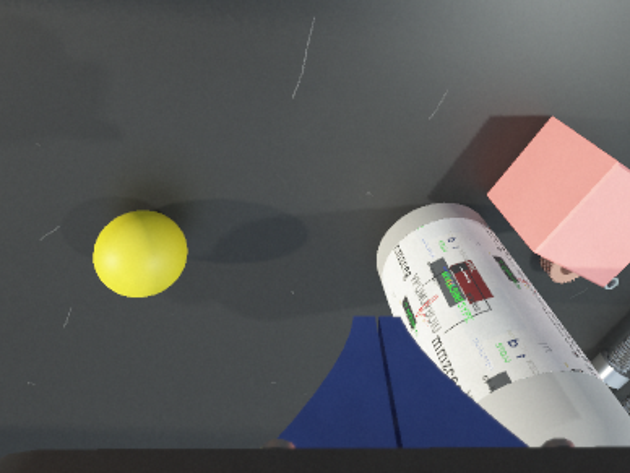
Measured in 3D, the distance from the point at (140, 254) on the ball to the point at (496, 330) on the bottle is 0.15 metres.
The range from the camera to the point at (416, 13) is 0.192 metres.
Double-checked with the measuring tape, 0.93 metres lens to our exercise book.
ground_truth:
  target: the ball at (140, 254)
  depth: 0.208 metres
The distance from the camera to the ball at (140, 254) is 0.208 metres.
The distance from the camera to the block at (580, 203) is 0.198 metres.
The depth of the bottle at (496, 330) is 0.183 metres.
